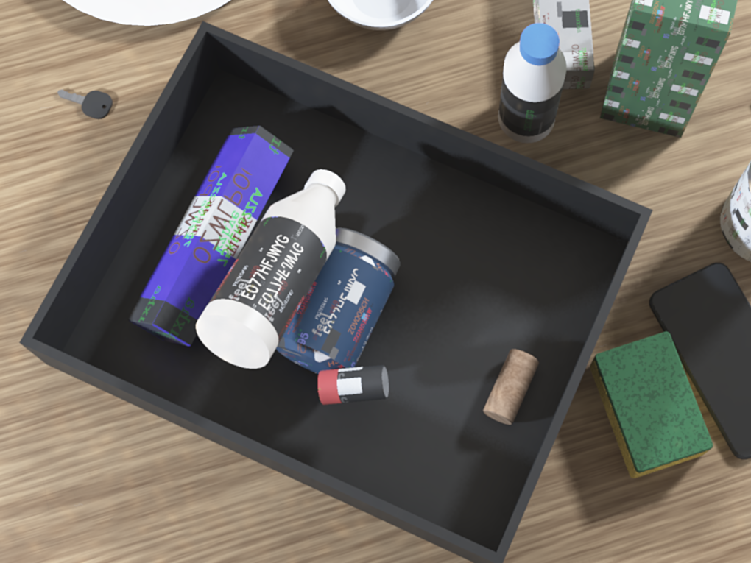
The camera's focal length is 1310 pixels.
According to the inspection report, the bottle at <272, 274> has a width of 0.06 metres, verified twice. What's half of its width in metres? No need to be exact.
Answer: 0.03 metres
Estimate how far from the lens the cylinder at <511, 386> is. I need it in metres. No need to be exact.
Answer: 1.07 metres
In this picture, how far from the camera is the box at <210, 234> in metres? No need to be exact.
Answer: 1.08 metres
